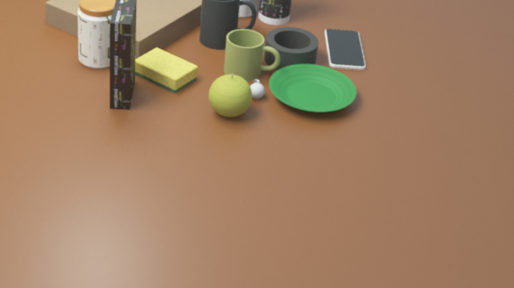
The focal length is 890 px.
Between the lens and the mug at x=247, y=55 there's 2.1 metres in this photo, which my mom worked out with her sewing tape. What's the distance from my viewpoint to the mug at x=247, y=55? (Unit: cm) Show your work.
Depth ≈ 210.0 cm (given)
There's nothing to calculate: the depth is 210.0 cm.
